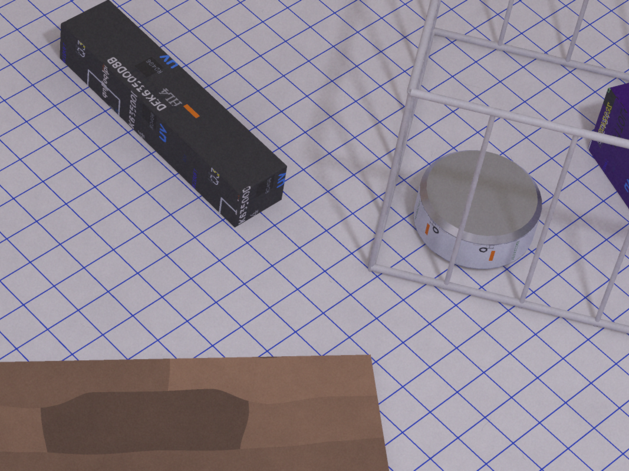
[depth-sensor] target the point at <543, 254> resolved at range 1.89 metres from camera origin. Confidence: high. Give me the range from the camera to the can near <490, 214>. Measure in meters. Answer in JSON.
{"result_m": 1.85}
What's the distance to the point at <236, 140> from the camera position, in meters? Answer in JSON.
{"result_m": 1.87}
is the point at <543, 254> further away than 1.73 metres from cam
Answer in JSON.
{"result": true}
